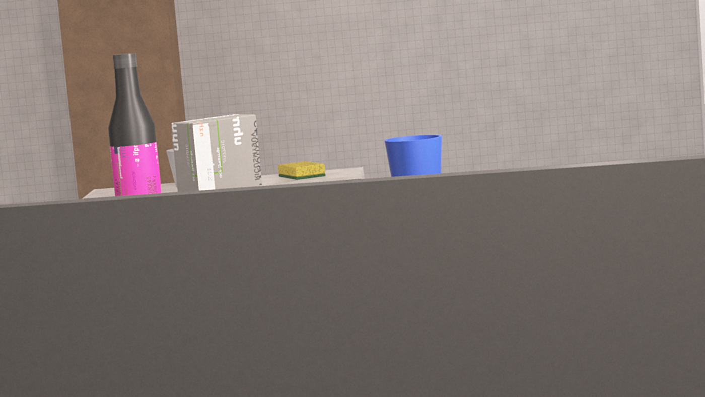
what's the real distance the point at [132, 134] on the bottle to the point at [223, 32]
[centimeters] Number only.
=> 262.4
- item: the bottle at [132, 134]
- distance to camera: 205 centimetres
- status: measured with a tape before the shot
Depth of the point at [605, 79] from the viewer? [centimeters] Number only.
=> 466.7
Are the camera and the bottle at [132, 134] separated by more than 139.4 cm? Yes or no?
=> Yes
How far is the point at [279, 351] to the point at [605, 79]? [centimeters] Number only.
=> 362.6
